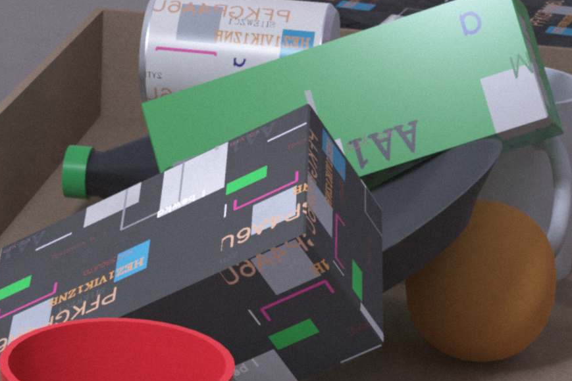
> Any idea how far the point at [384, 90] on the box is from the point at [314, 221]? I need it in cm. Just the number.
23.4
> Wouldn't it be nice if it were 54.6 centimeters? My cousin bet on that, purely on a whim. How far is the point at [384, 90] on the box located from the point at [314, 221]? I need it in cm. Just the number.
23.4
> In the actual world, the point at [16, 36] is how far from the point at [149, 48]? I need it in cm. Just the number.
230.1
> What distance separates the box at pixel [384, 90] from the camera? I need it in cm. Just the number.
107.8
